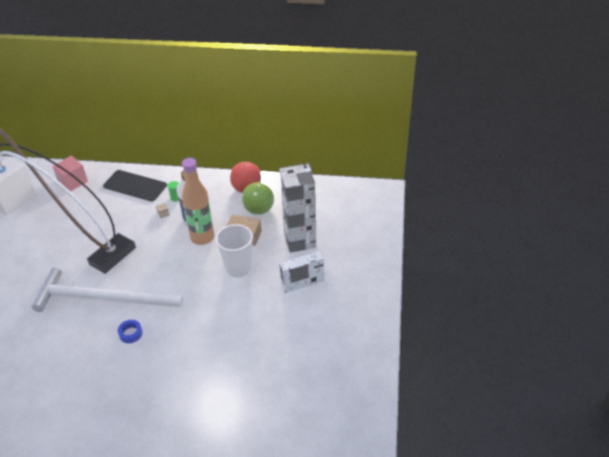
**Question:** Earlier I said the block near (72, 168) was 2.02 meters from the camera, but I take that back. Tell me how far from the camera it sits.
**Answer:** 1.8 meters.

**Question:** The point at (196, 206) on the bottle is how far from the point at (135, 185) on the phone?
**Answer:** 0.32 meters.

